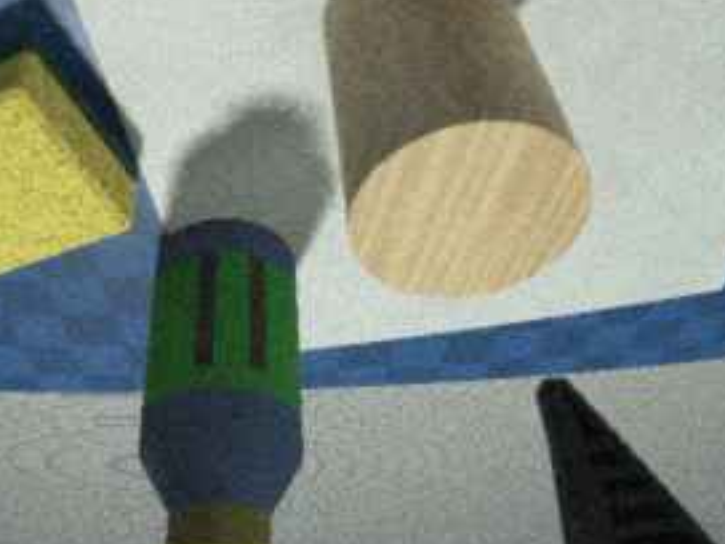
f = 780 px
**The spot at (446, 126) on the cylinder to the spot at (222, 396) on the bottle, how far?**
109 millimetres

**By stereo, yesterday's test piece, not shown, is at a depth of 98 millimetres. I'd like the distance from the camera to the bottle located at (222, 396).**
212 millimetres

